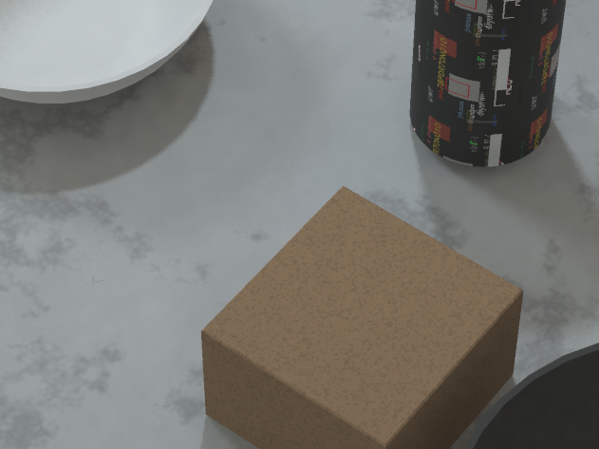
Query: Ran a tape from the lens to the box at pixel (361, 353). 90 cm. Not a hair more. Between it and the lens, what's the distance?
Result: The distance from the camera to the box at pixel (361, 353) is 90 cm.
